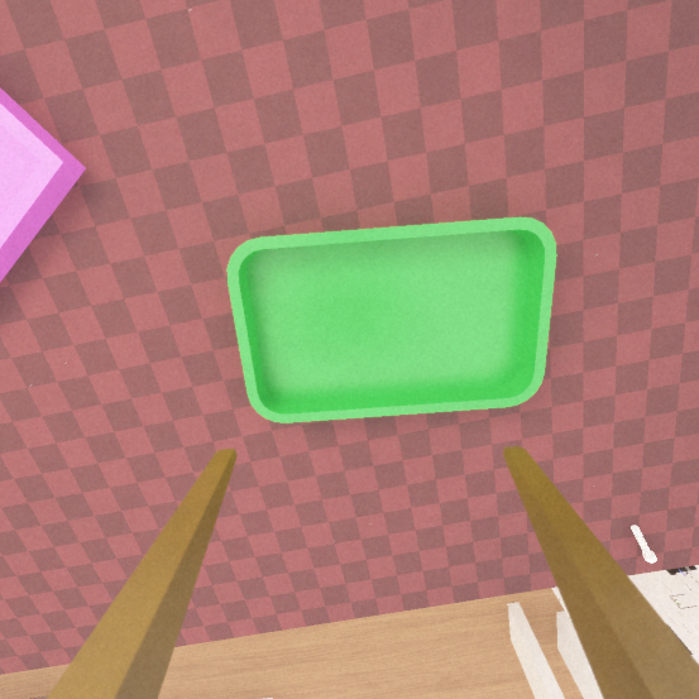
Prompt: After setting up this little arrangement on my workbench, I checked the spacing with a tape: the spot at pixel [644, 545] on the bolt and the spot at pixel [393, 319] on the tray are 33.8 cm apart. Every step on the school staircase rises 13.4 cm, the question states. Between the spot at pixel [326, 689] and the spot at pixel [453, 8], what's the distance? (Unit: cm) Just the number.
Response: 308.4

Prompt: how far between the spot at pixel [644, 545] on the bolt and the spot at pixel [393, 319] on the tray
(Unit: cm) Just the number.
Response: 33.8

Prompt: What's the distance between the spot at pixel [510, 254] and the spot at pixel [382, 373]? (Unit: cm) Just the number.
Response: 13.2

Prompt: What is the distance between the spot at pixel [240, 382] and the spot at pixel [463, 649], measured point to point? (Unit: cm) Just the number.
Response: 265.2

